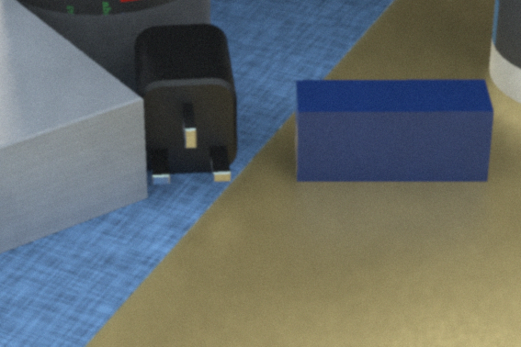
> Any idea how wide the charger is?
34mm
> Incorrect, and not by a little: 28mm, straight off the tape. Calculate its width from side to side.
28mm
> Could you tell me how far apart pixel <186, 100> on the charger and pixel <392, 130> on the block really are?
62mm
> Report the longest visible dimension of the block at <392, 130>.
58mm
